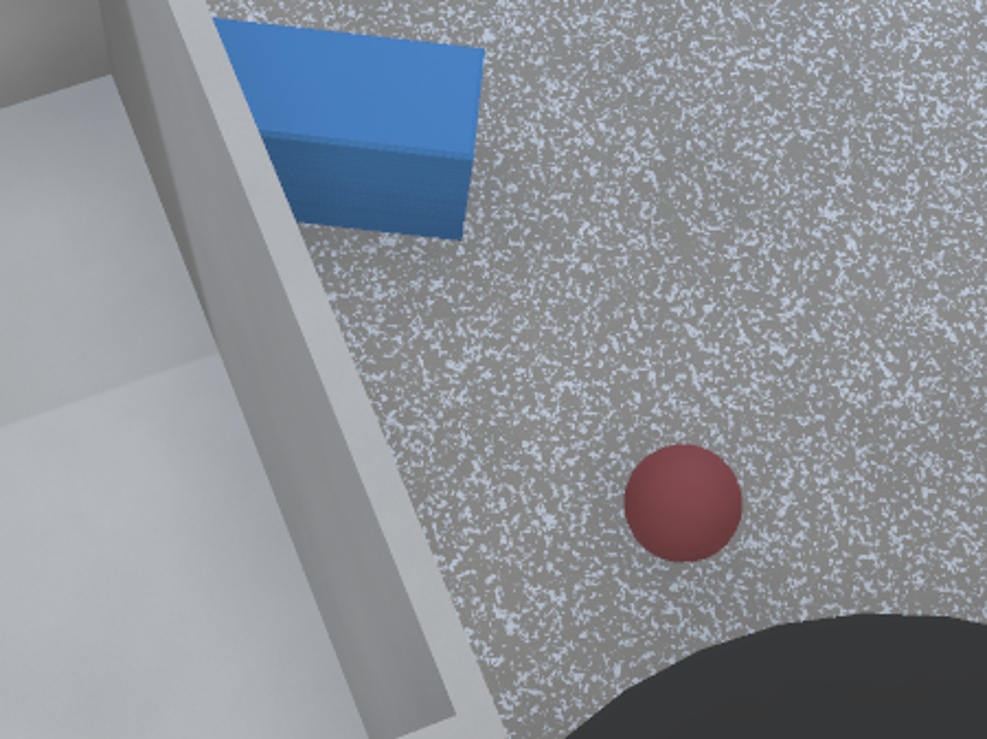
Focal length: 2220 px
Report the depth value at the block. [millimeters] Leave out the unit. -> 595
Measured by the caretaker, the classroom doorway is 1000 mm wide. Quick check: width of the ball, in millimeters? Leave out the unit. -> 31
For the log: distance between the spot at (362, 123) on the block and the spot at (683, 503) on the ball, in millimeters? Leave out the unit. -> 132
